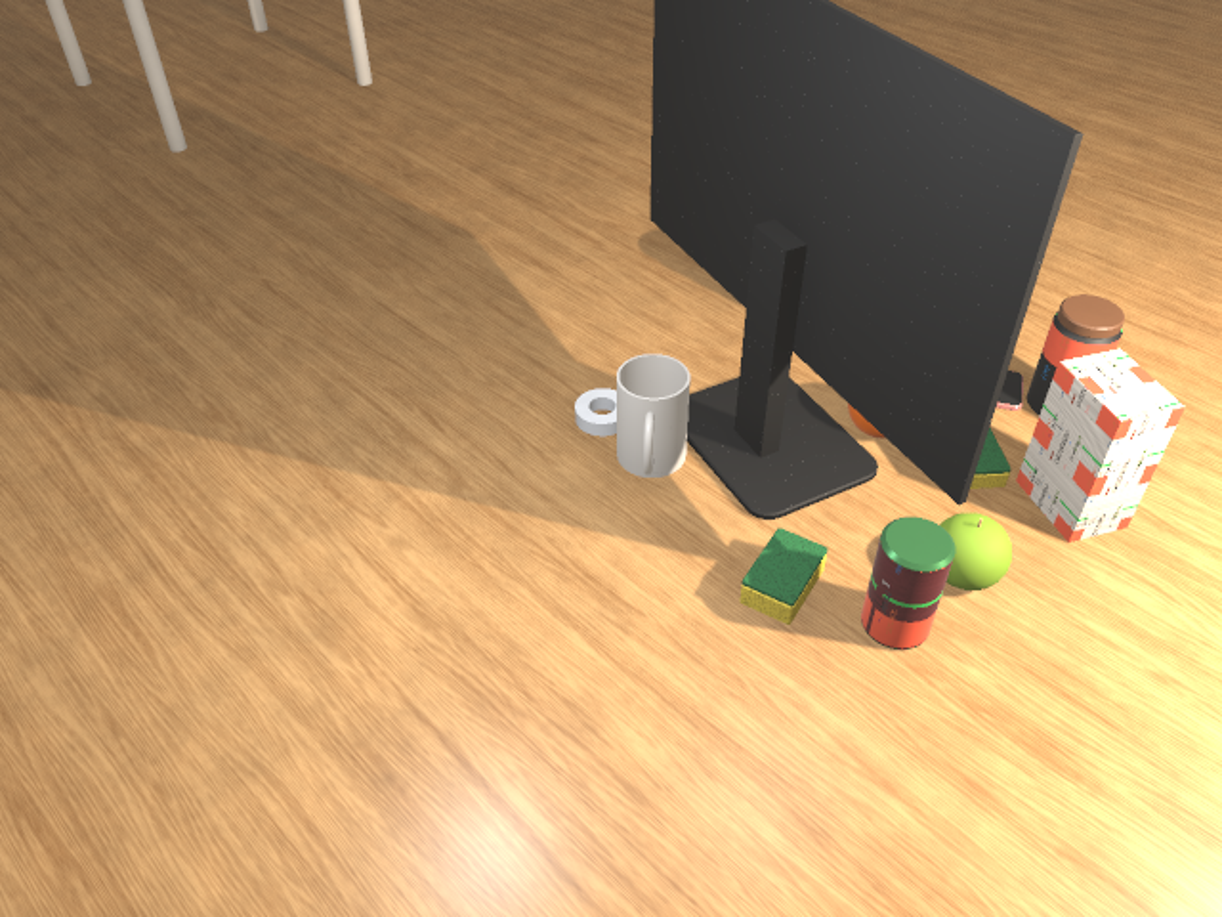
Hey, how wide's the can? Edge to edge, the can spans 6.3 cm.
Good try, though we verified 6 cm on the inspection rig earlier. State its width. The width across the can works out to 6 cm.
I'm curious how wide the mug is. The true width of the mug is 7.1 cm.
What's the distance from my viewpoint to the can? The camera sees the can at a depth of 87.9 cm.
